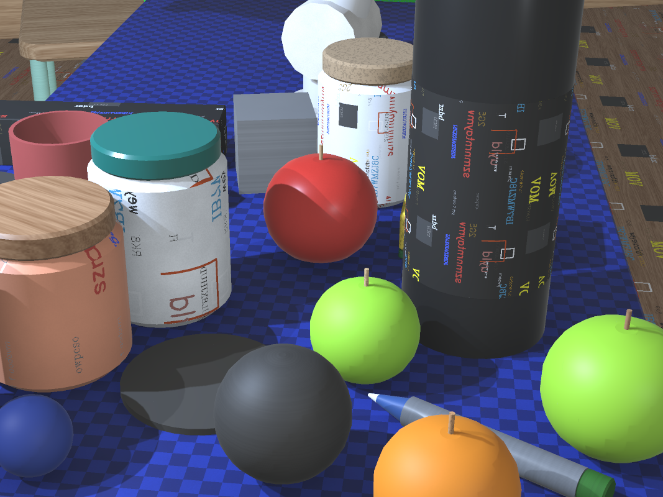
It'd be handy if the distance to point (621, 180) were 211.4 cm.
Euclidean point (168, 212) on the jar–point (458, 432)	23 cm
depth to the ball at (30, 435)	50 cm
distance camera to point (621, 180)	246.5 cm
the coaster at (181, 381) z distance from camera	58.9 cm
